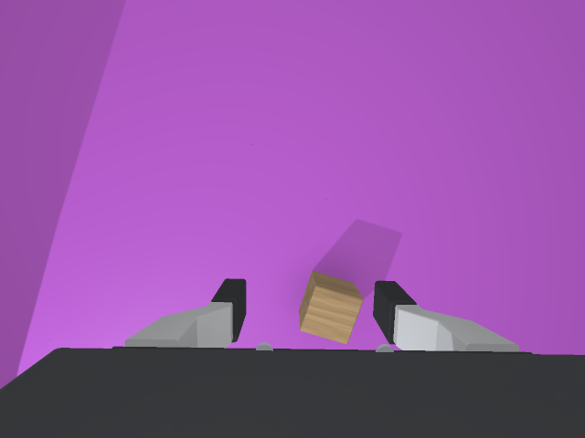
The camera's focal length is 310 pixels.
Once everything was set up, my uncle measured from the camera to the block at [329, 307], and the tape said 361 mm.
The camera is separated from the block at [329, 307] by 361 mm.
